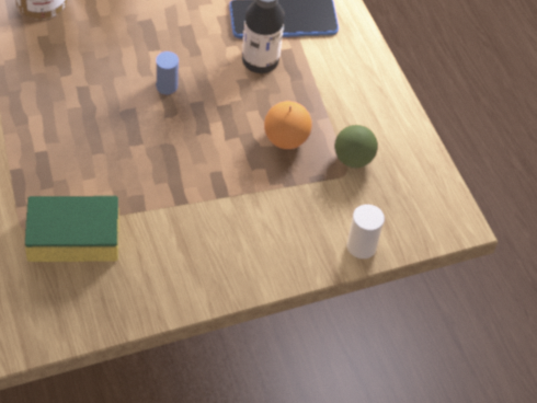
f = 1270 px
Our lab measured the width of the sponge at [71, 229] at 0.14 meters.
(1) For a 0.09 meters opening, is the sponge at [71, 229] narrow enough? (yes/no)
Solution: No
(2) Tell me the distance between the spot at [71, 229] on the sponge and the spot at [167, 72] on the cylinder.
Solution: Approximately 0.34 meters
